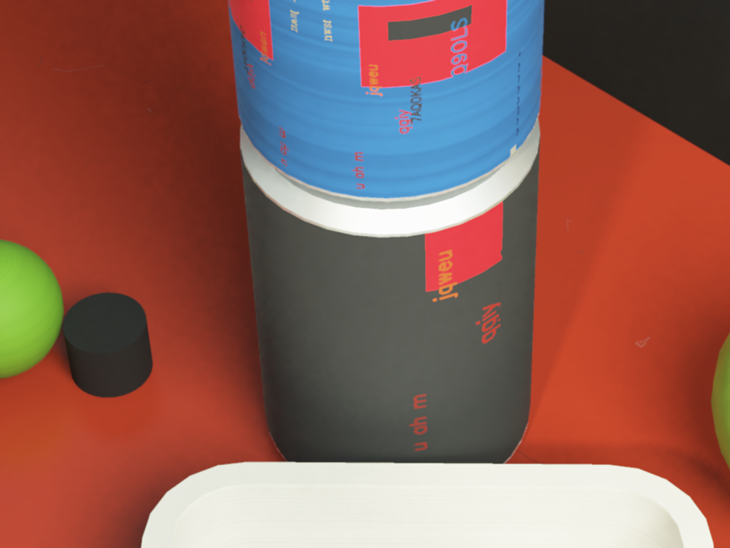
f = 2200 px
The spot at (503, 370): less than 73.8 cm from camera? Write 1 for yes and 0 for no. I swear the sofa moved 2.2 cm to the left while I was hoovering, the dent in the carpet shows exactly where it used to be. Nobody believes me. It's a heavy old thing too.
1

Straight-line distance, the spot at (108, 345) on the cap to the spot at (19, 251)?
~3.7 cm

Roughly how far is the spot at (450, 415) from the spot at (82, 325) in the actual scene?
~11.6 cm

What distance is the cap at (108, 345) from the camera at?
~61.4 cm

